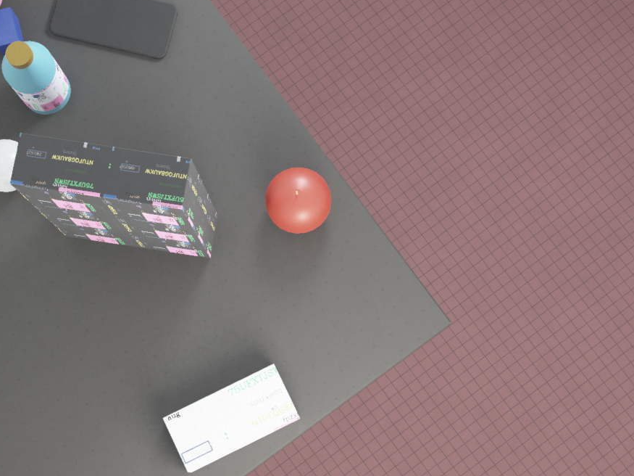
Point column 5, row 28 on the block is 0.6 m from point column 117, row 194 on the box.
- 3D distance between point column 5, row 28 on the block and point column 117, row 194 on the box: 0.6 m
